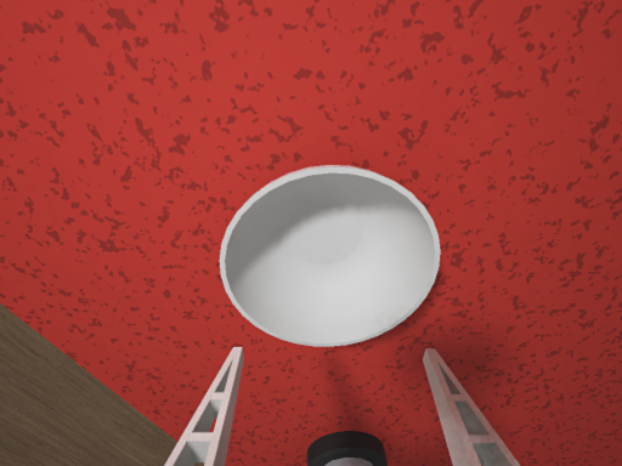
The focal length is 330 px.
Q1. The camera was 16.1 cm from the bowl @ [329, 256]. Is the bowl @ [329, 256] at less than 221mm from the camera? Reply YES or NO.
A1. YES

